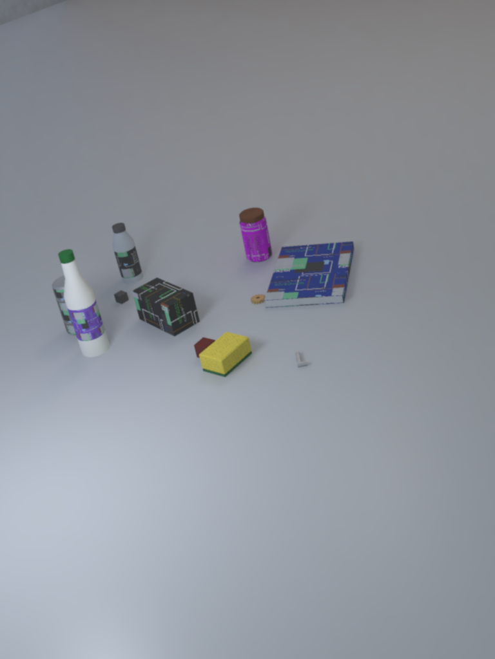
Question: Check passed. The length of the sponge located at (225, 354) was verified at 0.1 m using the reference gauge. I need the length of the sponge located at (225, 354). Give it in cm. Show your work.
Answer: Physical span = 10.0 cm (from the question)
So the length is 10.0 cm.
